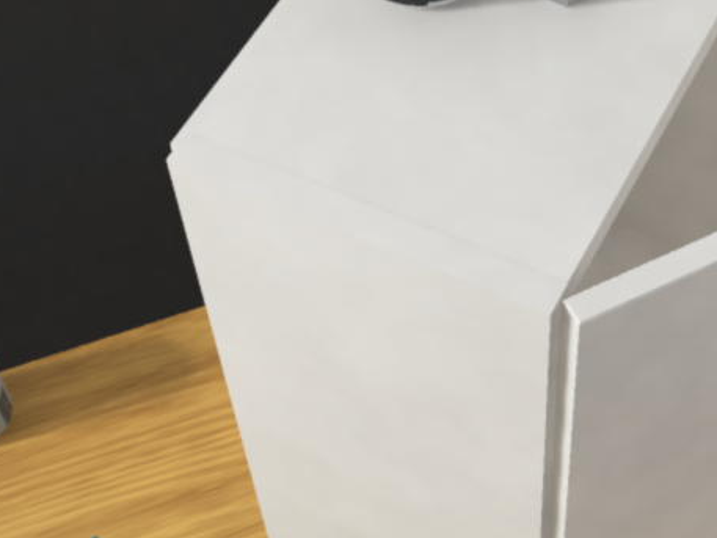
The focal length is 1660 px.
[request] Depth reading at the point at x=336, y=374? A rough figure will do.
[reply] 81 centimetres
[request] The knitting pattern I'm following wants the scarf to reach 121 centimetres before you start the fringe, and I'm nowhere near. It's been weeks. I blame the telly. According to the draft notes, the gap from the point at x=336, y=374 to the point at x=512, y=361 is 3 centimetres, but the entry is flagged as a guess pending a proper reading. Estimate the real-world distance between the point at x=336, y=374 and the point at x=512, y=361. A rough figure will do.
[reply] 12 centimetres
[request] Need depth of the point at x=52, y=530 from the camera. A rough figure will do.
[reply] 131 centimetres
